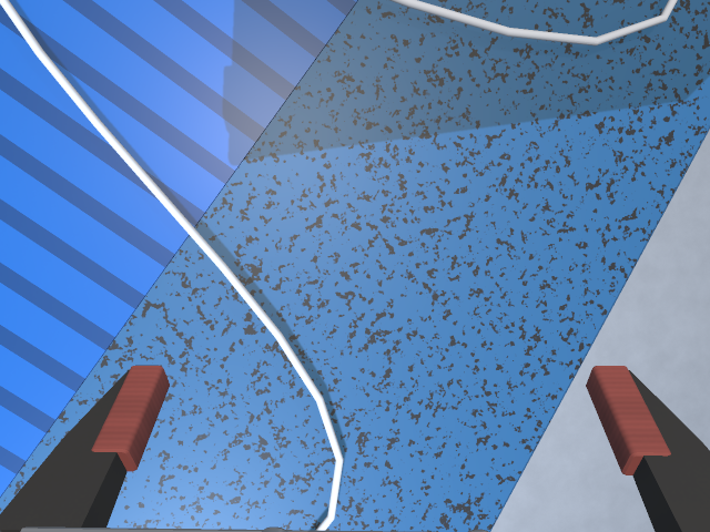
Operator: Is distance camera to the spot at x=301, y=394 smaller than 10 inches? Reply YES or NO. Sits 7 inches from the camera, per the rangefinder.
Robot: YES.
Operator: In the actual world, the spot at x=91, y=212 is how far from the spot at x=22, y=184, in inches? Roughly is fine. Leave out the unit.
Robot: 1
